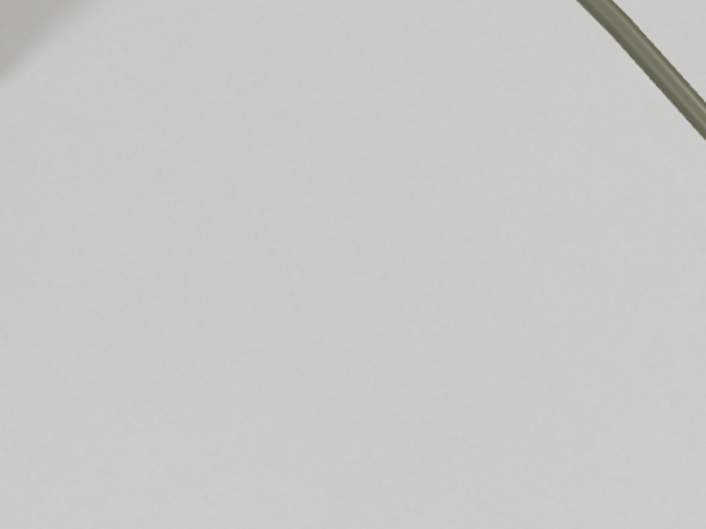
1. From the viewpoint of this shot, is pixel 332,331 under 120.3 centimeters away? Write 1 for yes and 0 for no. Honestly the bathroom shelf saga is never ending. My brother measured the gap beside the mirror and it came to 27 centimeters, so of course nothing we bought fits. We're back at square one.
0
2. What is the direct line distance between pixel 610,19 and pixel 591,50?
32.1 centimeters
